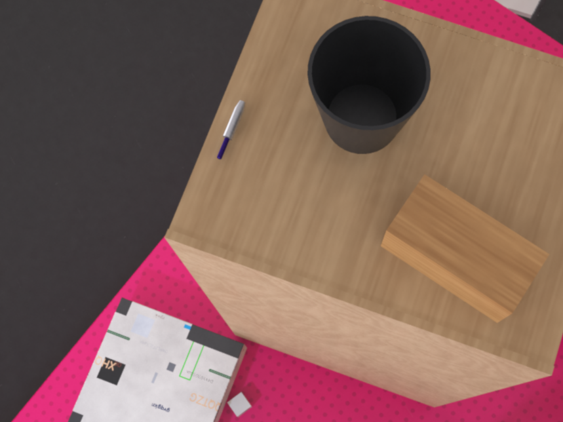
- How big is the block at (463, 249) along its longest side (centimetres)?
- ~10.3 cm
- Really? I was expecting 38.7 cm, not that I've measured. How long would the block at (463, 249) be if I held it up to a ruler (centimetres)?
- ~10.3 cm
